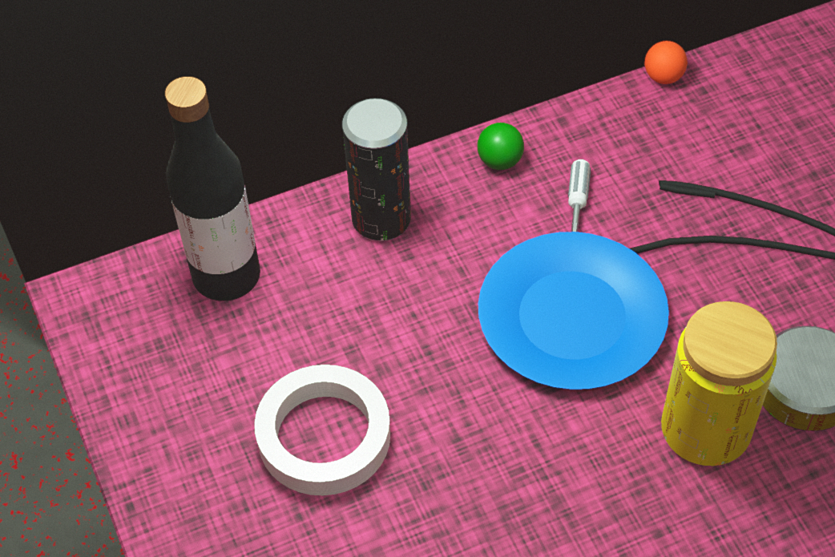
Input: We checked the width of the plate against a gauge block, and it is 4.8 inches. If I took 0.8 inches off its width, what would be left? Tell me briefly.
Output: It works out to 4 inches.
